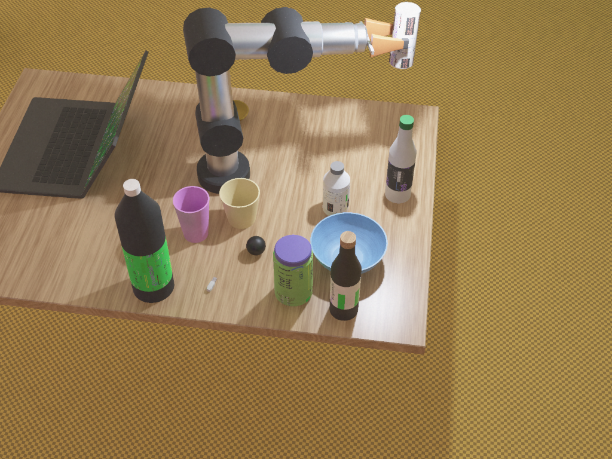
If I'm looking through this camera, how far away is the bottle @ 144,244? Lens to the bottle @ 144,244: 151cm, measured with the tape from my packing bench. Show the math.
Depth = 151.0 cm (from the question)
So the depth is 151.0 cm.
